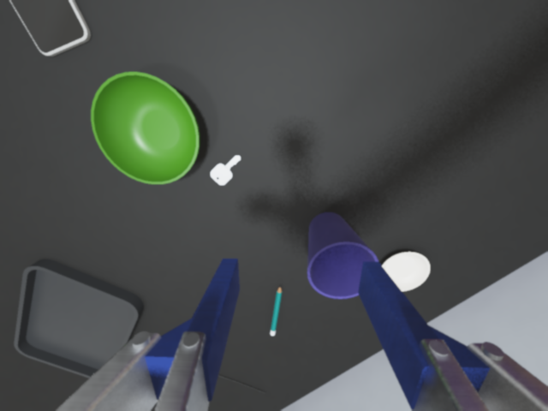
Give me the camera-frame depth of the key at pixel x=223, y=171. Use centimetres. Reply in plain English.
About 32.6 cm.
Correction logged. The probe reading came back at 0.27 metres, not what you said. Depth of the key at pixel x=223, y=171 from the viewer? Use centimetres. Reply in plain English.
It's 27 cm, as stated.
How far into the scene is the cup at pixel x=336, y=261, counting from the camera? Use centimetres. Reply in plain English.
That's 27.4 cm.
